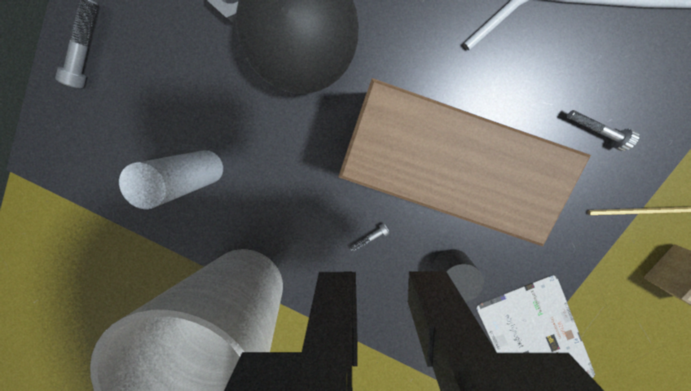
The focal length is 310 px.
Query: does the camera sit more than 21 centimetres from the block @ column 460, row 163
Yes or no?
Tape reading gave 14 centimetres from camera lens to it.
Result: No
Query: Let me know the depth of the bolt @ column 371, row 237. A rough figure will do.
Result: ~22 centimetres
